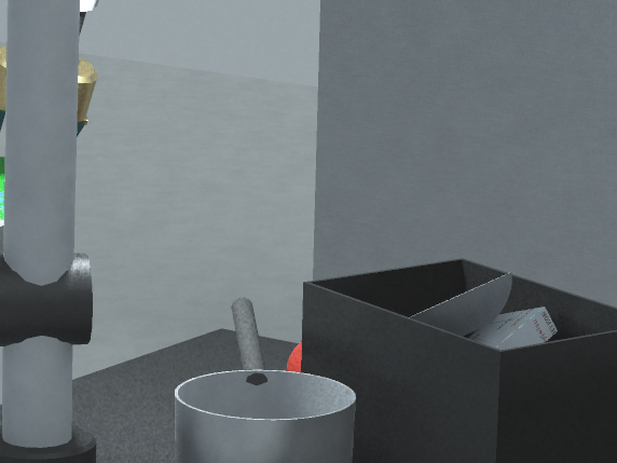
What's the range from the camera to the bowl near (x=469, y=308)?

2.83 metres.

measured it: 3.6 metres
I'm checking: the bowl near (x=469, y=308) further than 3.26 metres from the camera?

Yes.

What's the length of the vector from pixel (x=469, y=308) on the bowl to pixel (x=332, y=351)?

0.2 metres.

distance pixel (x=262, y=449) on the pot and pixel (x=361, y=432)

0.22 metres.

